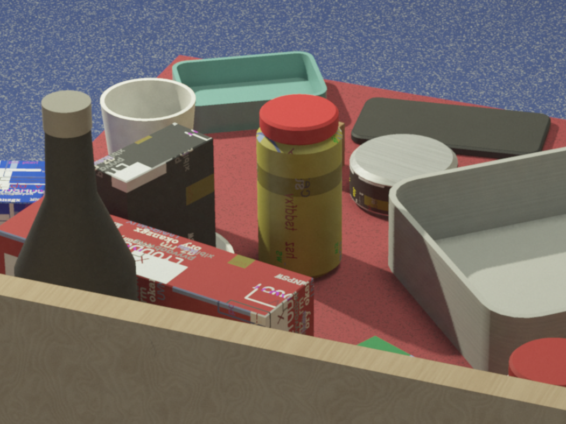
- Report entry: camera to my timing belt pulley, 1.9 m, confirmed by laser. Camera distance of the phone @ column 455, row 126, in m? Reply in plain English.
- The camera is 2.26 m from the phone @ column 455, row 126.
